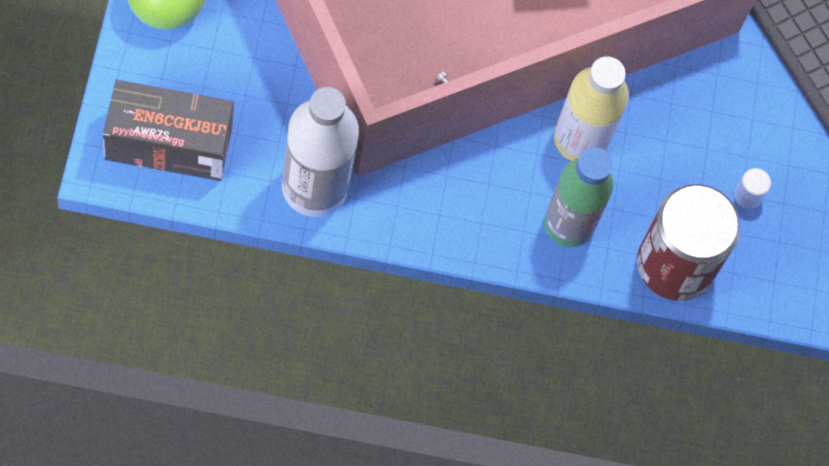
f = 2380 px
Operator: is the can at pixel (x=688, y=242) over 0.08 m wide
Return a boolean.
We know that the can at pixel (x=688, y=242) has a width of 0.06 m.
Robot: False
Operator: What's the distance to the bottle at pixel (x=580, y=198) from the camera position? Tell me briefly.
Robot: The bottle at pixel (x=580, y=198) has a depth from the camera of 1.72 m.
